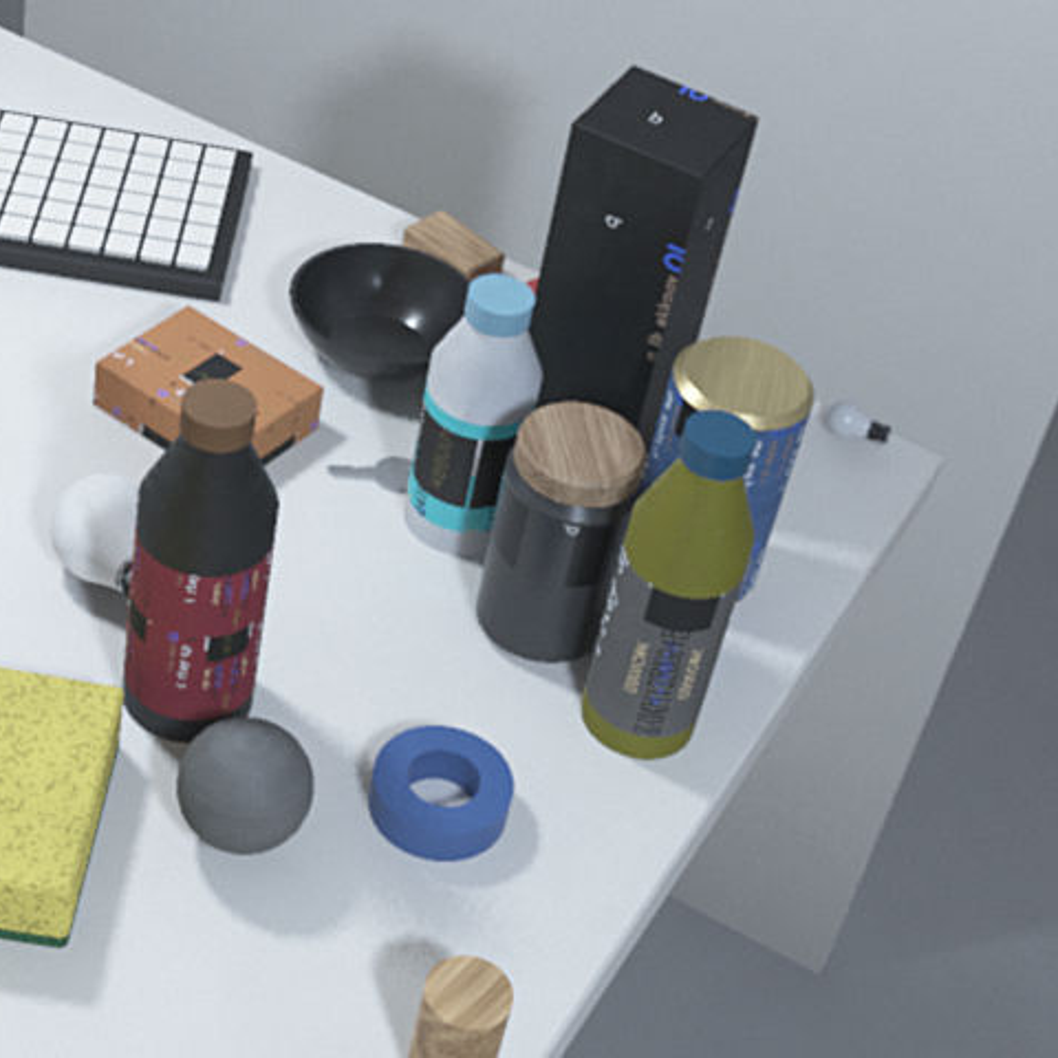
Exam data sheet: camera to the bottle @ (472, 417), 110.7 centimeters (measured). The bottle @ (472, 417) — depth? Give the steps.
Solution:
Depth ~ 110.7 cm (given)
Answer: 110.7 cm
